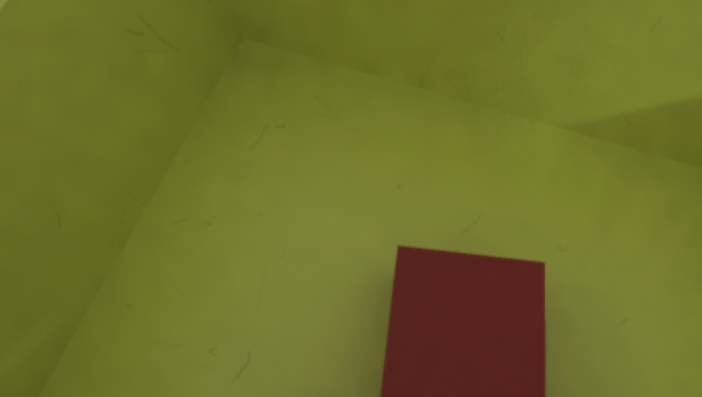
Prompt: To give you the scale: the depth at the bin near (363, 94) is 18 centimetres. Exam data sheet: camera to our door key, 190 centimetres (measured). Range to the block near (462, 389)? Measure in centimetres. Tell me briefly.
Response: Depth: 12.4 centimetres.

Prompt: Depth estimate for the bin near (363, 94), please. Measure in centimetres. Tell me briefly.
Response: It's 18 centimetres.

